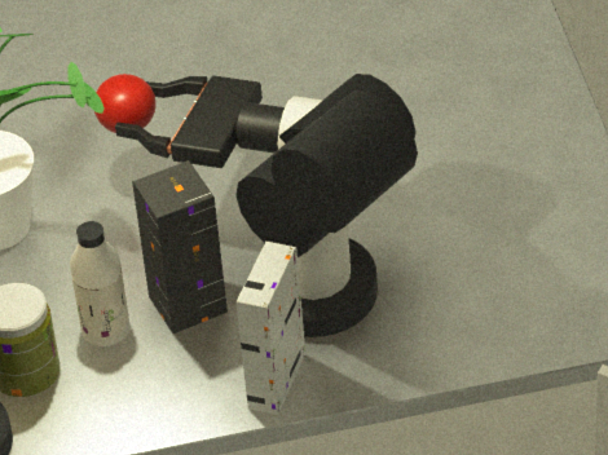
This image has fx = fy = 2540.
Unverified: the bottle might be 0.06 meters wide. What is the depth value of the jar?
2.78 meters from the camera.
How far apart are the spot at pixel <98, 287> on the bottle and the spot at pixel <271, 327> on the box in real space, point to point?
It's about 0.23 meters.
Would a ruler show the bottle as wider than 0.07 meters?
No
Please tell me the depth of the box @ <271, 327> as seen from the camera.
2.74 meters or so.
